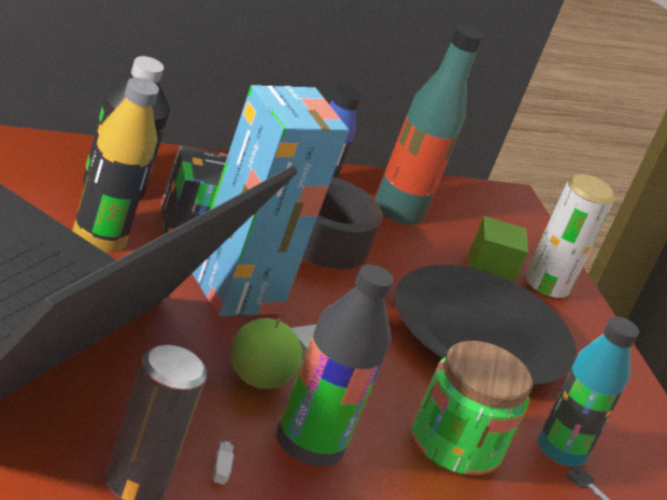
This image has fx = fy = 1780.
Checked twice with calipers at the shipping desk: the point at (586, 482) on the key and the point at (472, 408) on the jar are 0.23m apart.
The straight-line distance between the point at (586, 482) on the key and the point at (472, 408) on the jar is 0.23m.
